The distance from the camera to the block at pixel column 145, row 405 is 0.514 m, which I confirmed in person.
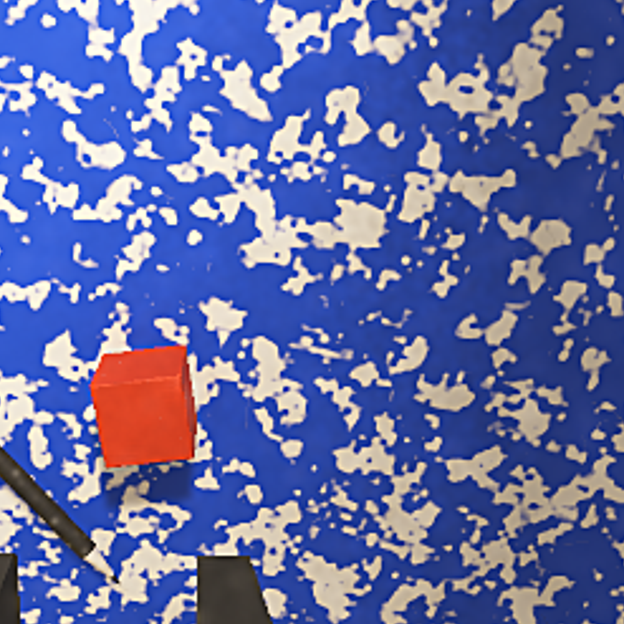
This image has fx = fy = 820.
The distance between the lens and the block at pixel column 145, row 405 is 0.514 m.
